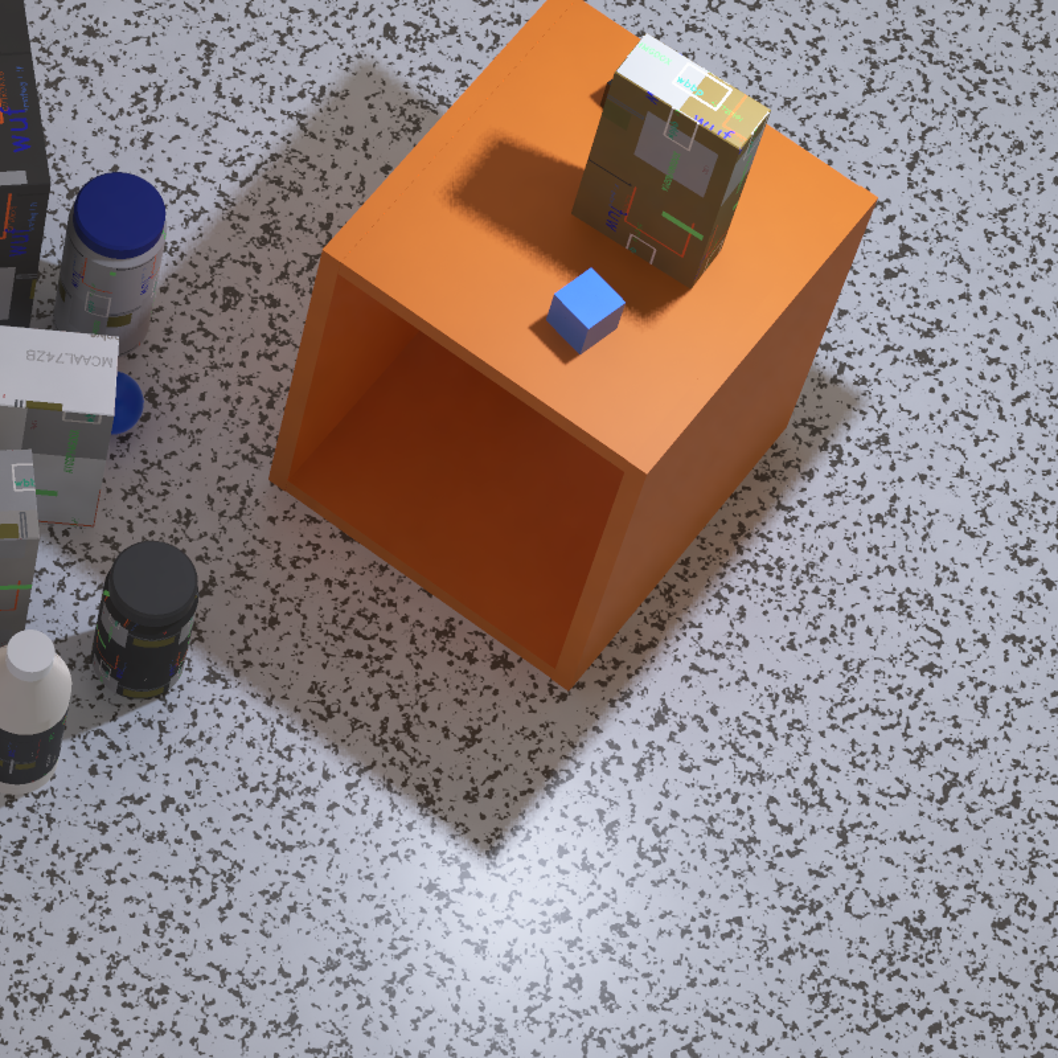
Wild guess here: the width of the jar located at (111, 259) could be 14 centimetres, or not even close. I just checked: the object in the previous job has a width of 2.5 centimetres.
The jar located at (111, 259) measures 6 centimetres across.
